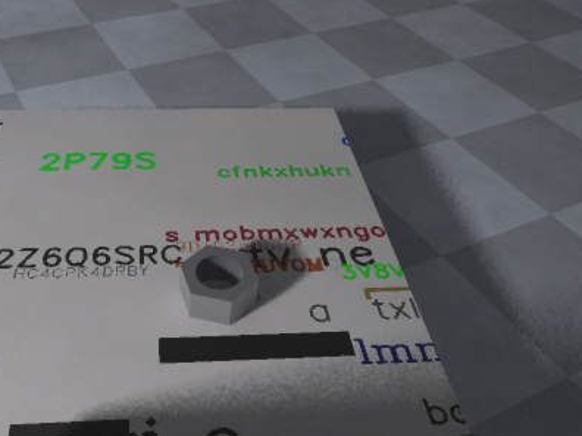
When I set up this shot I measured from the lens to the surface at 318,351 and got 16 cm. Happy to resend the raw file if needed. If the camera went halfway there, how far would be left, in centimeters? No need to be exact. 8 cm
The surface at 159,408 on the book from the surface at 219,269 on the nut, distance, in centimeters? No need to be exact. 4 cm
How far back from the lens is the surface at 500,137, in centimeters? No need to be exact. 30 cm
